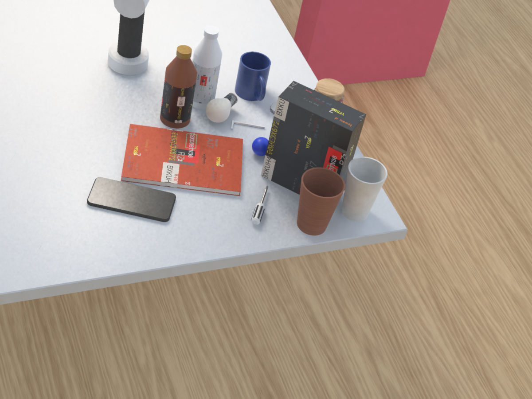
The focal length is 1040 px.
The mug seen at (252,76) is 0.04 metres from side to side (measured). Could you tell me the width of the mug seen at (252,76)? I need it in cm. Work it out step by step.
Actual span ≈ 4.0 cm (as stated)
So the width is 4.0 cm.
